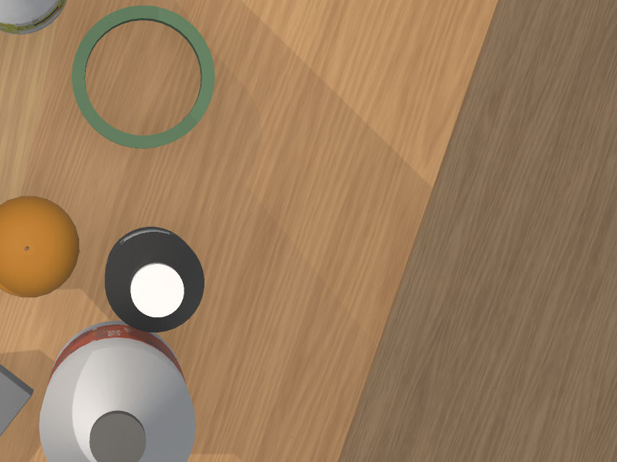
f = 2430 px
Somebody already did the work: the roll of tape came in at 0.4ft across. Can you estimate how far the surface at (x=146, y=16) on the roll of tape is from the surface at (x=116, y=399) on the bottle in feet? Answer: approx. 1.5ft
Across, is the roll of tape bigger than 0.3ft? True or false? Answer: true
